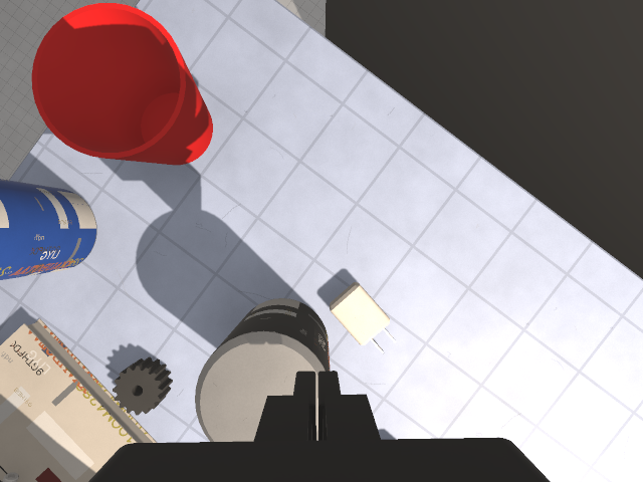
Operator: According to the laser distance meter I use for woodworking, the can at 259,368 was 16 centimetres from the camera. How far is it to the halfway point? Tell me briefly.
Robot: Going by the figure you gave, it's 8 centimetres.
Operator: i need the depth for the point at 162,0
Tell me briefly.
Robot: The point at 162,0 is at a depth of 24 centimetres.
